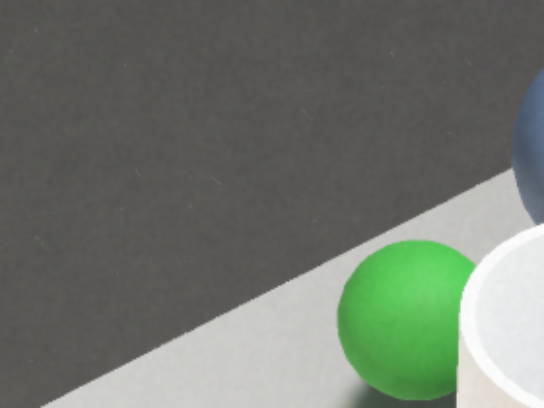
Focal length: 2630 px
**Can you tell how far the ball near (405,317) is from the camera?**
Roughly 633 millimeters.

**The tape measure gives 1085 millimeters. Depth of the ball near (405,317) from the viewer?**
1085 millimeters.

